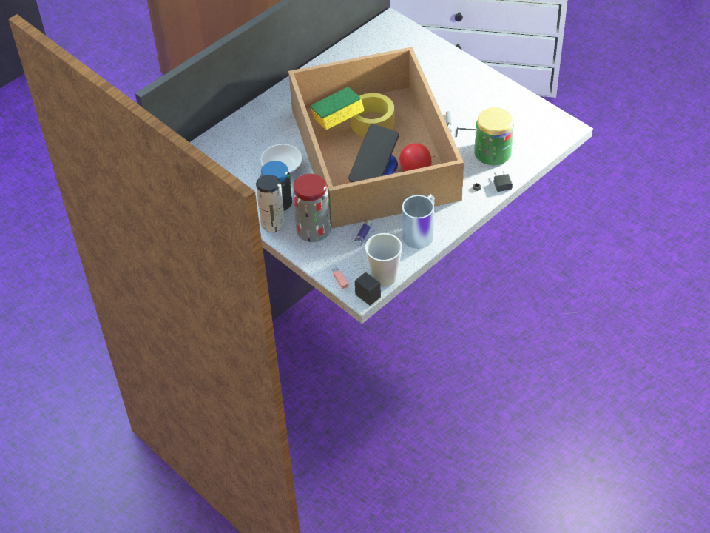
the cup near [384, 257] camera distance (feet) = 8.9
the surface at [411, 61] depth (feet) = 9.9
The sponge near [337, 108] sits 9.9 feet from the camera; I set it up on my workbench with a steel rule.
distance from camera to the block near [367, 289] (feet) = 8.9
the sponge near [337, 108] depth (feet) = 9.9
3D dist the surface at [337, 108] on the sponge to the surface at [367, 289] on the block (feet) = 1.7
